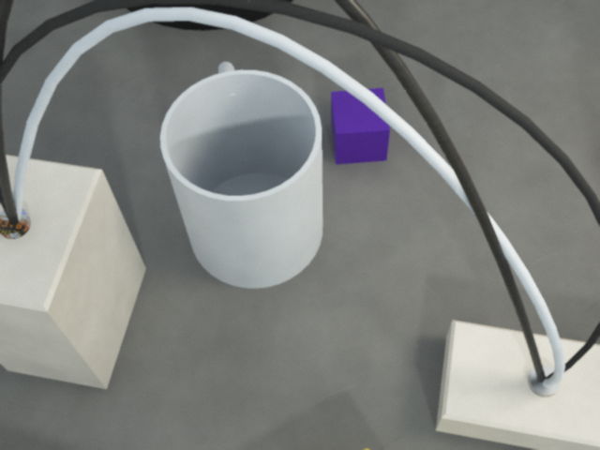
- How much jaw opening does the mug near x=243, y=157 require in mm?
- 87 millimeters
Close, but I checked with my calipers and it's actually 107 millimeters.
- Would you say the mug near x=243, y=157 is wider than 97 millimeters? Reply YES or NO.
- YES
